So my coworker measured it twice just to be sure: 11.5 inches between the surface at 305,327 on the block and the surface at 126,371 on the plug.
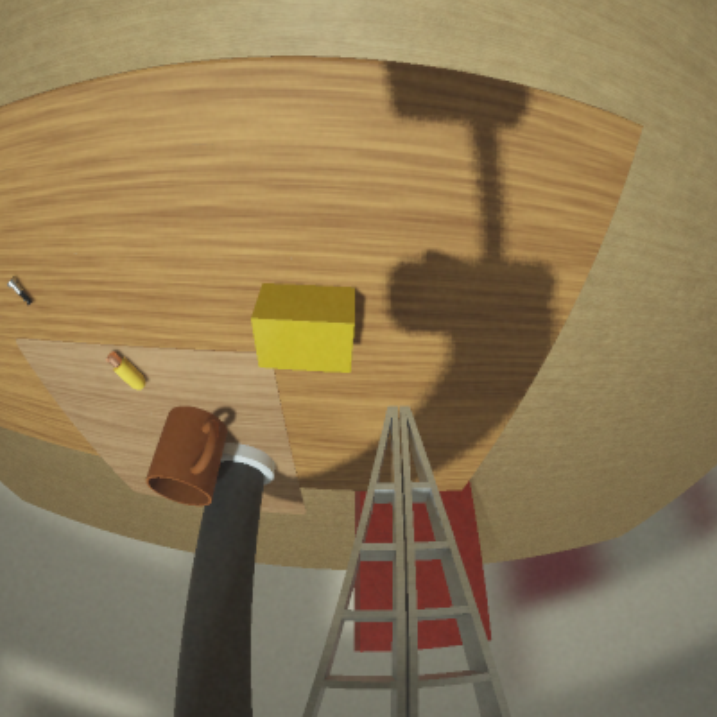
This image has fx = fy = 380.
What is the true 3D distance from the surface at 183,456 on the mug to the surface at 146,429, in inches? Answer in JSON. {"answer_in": 6.9}
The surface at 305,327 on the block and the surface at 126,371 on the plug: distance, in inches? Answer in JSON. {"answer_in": 11.5}
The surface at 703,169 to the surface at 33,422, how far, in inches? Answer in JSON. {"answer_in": 103.5}
